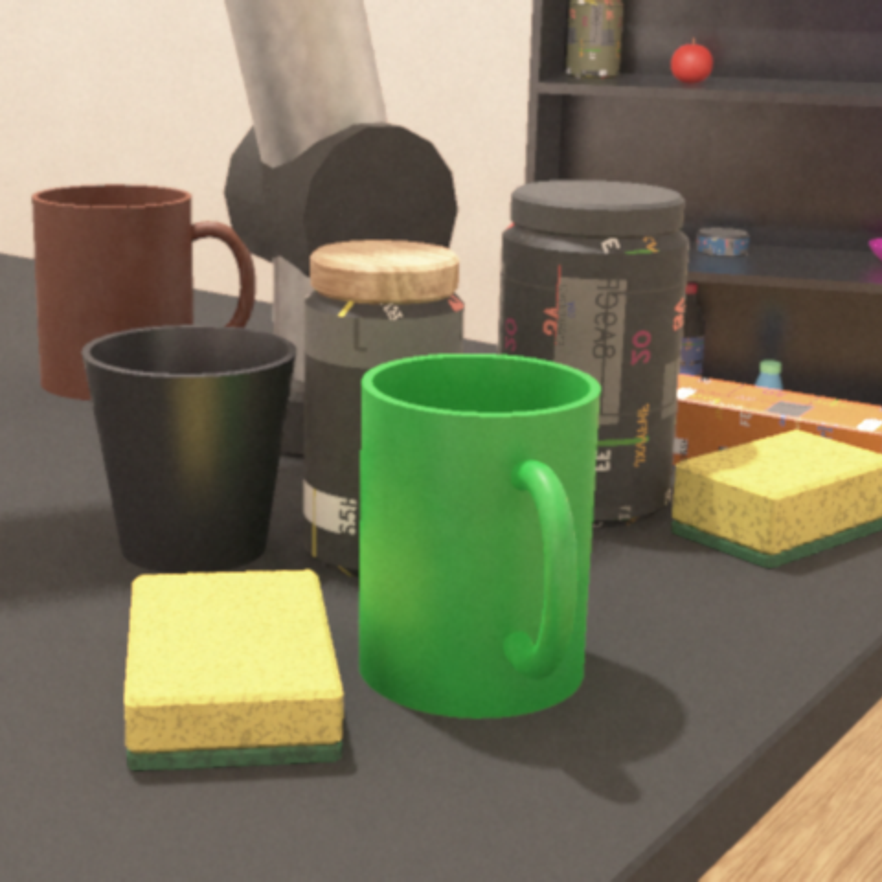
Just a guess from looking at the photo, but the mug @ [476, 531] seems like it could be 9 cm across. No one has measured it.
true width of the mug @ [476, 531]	8 cm
